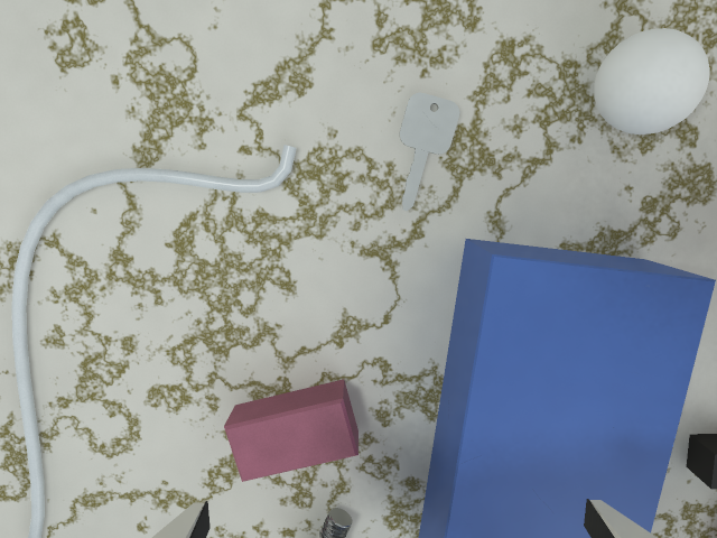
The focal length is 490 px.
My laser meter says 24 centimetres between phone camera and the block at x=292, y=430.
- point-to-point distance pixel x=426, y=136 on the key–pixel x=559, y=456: 15.6 centimetres.
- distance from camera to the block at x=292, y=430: 24 centimetres.
